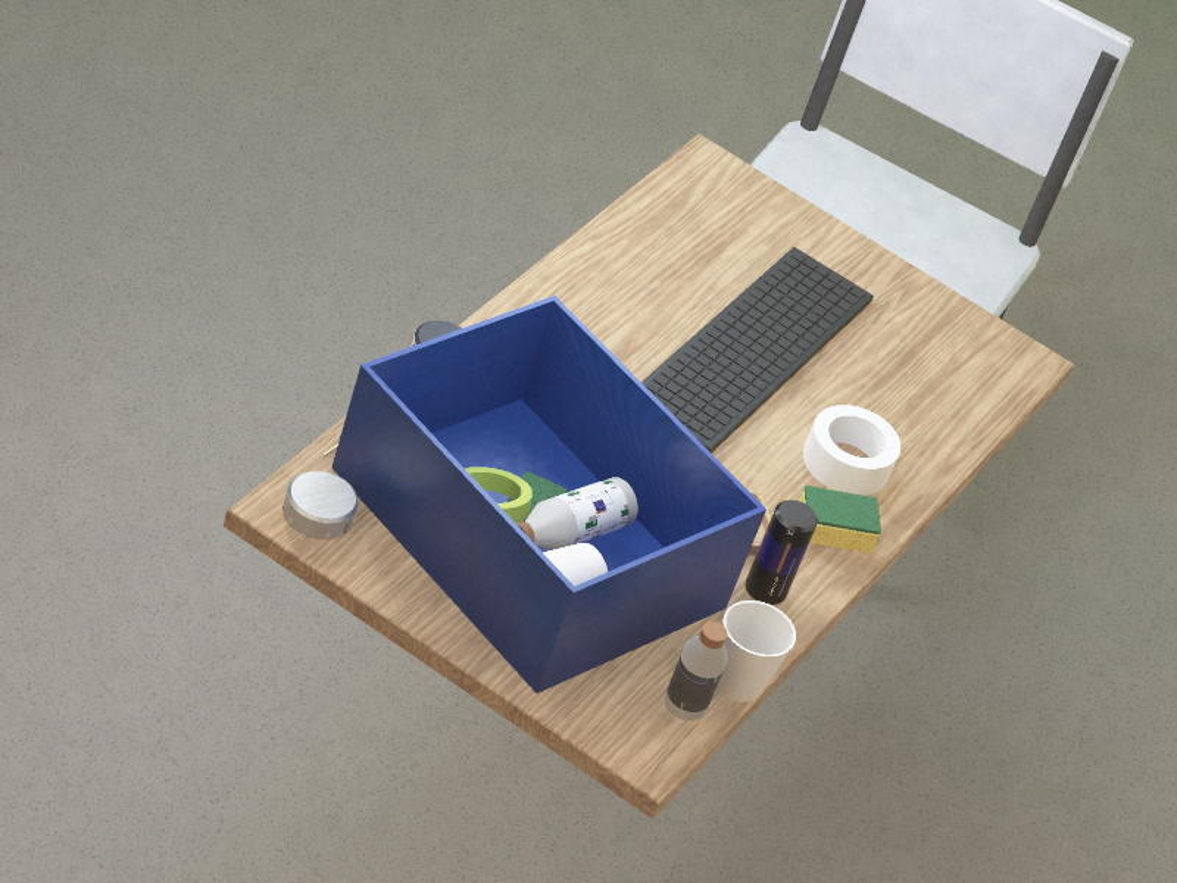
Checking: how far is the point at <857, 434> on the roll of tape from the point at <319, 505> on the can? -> 2.5 feet
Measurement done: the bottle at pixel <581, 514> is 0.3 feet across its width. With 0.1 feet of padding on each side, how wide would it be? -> 0.5 feet
